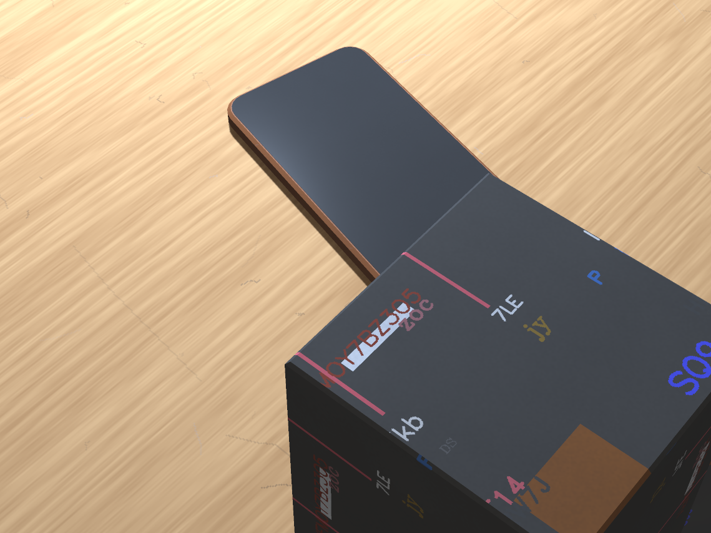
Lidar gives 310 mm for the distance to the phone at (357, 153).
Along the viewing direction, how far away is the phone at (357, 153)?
310 mm.

